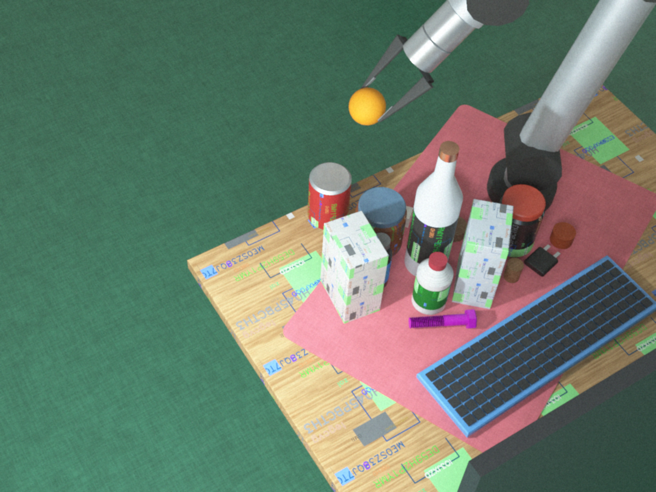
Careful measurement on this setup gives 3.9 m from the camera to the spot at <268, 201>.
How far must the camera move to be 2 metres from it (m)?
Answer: It works out to 1.9 metres.
